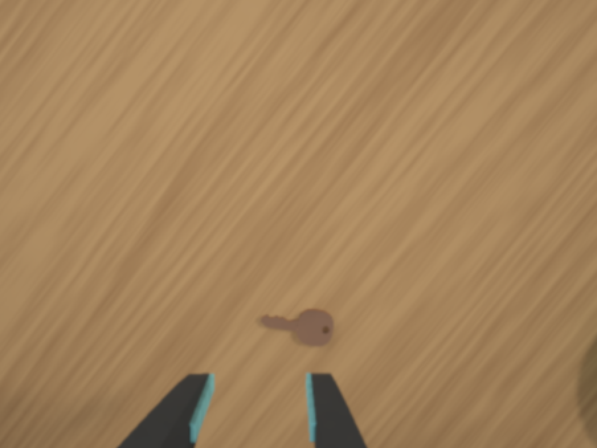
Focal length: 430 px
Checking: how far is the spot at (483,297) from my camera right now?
It's 9.3 inches away.
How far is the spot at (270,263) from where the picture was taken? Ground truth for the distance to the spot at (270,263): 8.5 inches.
8.5 inches from the camera.
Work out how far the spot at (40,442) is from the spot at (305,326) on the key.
I get 5.8 inches.
